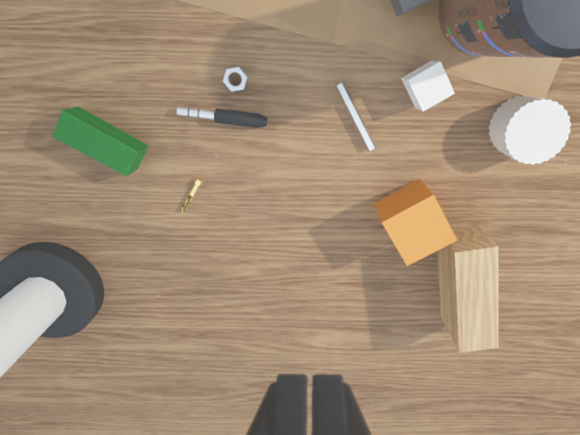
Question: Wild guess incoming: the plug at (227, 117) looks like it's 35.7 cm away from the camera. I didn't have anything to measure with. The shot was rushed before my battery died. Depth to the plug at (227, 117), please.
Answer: Approximately 32.2 cm.

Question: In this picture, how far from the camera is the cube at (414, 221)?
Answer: Approximately 31.1 cm.

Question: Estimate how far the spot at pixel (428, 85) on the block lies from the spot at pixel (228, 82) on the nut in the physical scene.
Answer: Approximately 14.7 cm.

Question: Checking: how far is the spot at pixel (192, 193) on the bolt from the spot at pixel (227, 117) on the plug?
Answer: Approximately 7.3 cm.

